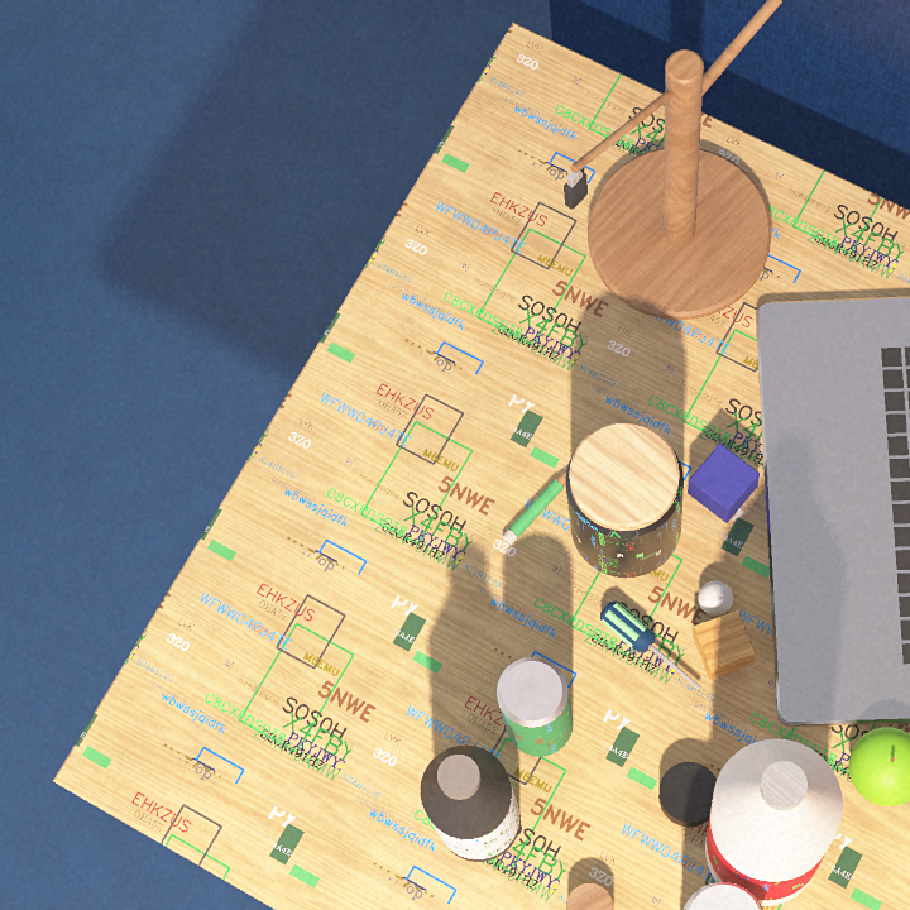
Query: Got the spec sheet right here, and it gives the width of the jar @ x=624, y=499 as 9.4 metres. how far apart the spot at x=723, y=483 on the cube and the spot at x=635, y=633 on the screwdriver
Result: roughly 0.14 metres
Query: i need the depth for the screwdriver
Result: roughly 1.87 metres
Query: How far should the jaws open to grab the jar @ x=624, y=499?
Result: It looks closer to 0.09 metres, so I'd double-check that 9.4 metres.
